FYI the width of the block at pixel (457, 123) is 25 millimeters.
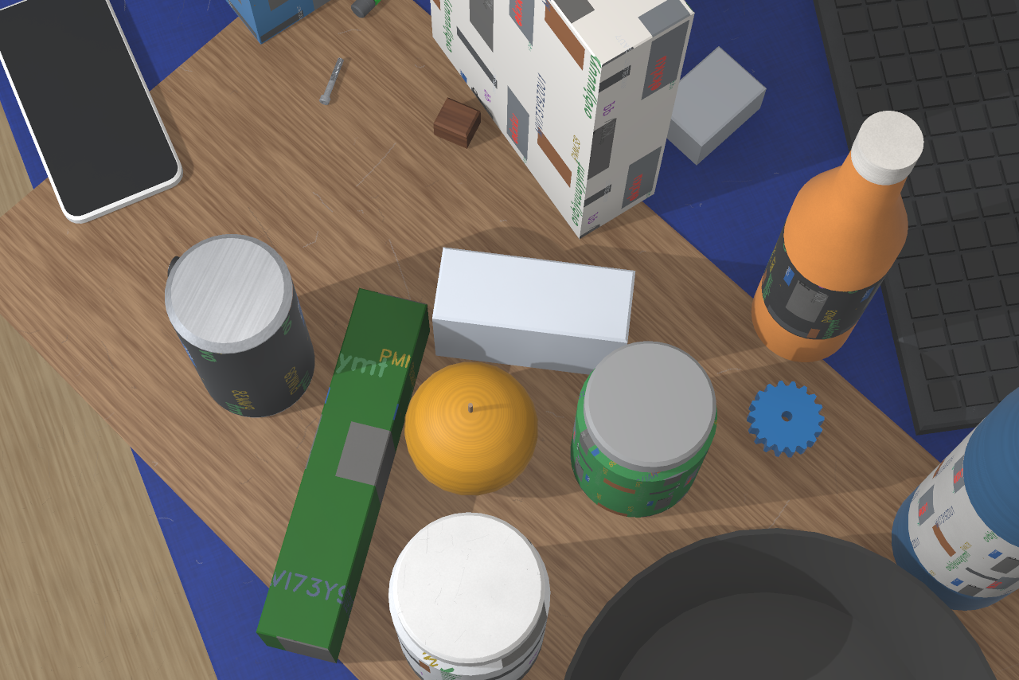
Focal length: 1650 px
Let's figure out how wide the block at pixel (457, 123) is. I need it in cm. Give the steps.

Actual size = 2.5 cm (from the question)
So the width is 2.5 cm.
